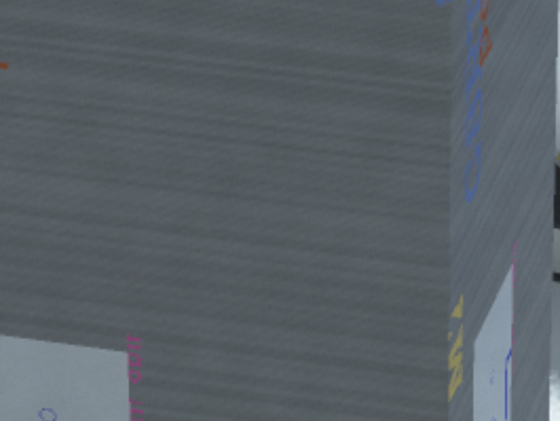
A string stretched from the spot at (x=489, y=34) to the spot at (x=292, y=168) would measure 3 cm.
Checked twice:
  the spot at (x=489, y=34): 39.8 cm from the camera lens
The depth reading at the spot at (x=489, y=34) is 39.8 cm.
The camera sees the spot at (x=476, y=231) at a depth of 40.4 cm.
